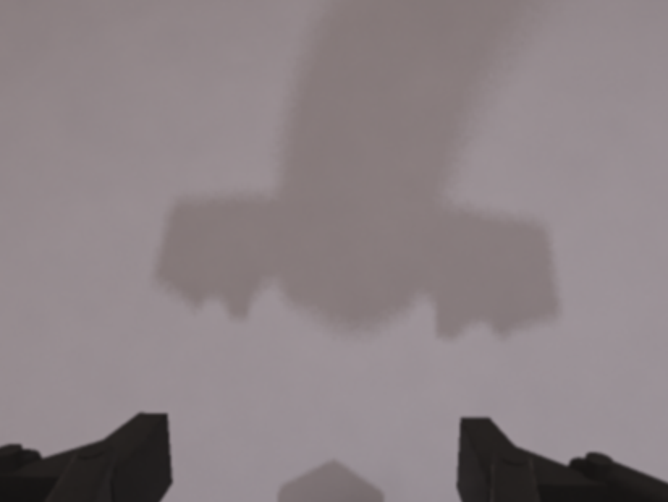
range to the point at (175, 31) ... 334 millimetres
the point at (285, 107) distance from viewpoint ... 274 millimetres
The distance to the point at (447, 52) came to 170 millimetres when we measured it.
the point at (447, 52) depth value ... 170 millimetres
